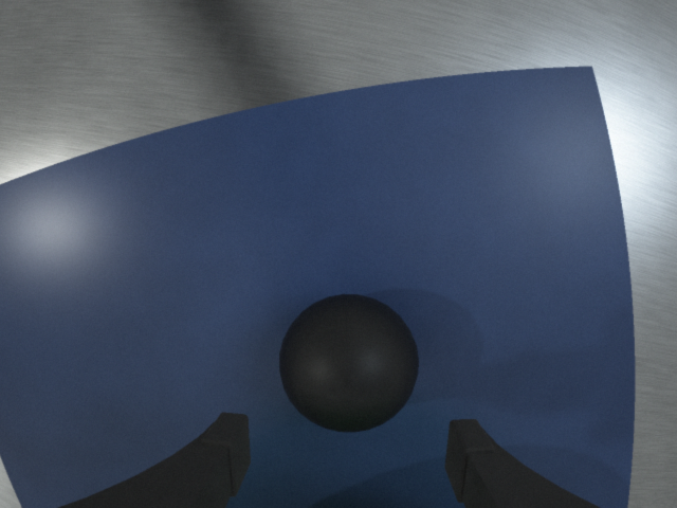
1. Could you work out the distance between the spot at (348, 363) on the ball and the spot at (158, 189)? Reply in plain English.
Roughly 3.5 inches in a straight line.
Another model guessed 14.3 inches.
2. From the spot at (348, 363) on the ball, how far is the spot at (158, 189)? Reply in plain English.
Around 3.5 inches.
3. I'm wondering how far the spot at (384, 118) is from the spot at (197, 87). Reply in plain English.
About 2.6 inches, straight-line.
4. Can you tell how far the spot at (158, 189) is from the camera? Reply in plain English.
Depth: 5.7 inches.
